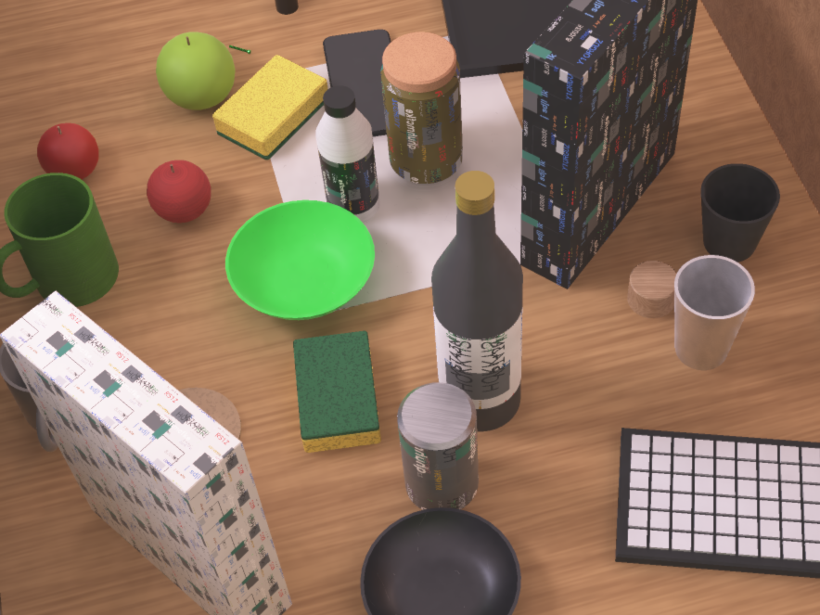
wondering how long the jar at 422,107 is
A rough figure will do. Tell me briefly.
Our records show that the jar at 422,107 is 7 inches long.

It's 7 inches, as stated.

